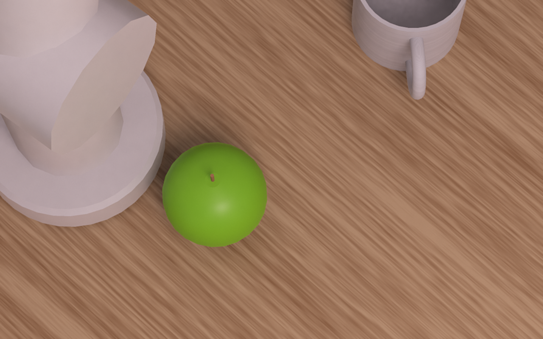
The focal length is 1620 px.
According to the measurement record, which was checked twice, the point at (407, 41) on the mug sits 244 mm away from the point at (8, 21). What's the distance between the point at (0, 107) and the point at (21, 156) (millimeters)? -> about 124 mm
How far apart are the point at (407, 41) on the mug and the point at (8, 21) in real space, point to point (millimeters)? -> 244 mm
